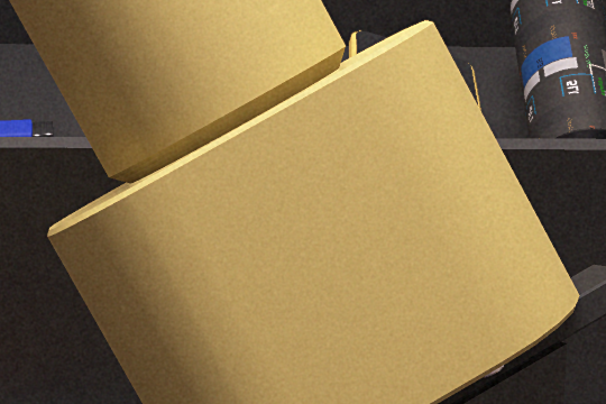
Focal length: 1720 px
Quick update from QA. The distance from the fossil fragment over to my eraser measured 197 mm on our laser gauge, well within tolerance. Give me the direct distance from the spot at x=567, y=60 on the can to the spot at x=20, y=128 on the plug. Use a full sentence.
Going straight from the spot at x=567, y=60 on the can to the spot at x=20, y=128 on the plug covers 311 mm.
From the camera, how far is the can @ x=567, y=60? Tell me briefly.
Measured from the camera, the can @ x=567, y=60 is 939 mm away.
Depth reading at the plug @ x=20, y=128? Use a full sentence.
The plug @ x=20, y=128 has a depth from the camera of 989 mm.
